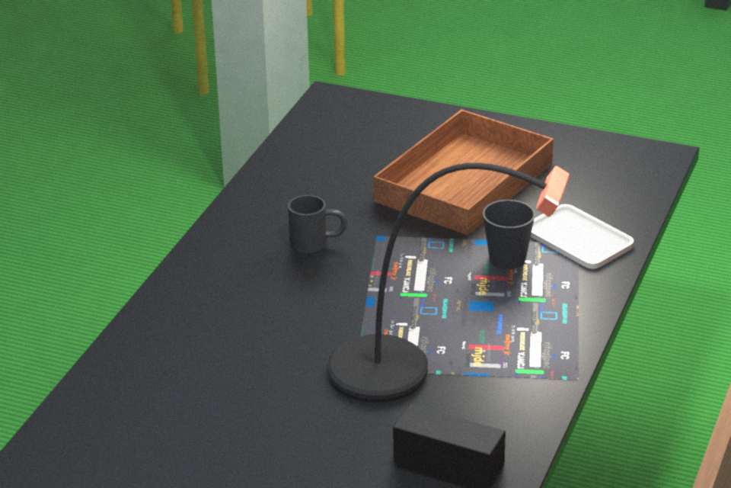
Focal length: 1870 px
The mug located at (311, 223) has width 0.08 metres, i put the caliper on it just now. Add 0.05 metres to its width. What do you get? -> It works out to 0.13 metres.
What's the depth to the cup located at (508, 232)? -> Depth: 2.49 metres.
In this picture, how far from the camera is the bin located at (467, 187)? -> The depth is 2.7 metres.
